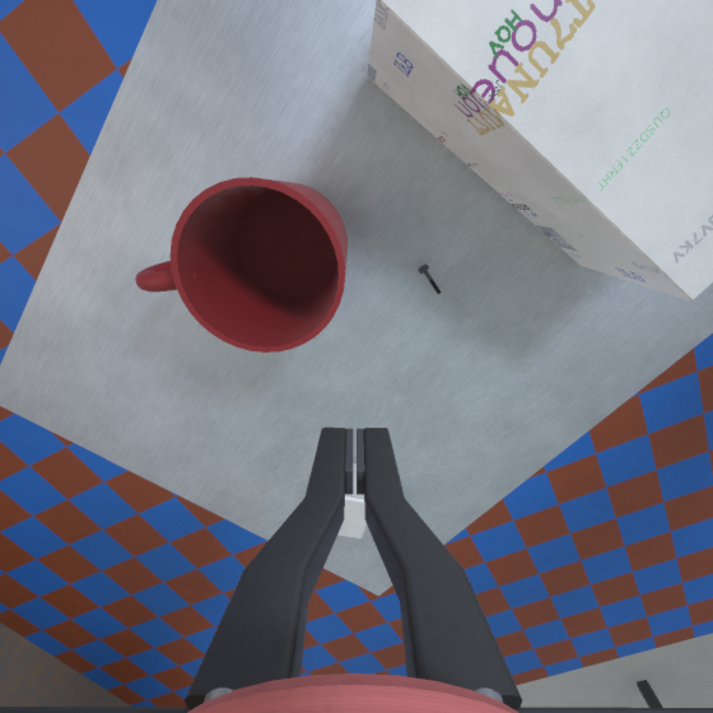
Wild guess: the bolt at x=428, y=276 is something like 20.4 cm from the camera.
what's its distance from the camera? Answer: approximately 25.2 cm
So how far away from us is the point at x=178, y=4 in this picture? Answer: approximately 19.5 cm
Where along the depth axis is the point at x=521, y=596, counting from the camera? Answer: approximately 40.9 cm
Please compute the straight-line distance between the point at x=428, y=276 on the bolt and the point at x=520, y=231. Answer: approximately 6.8 cm
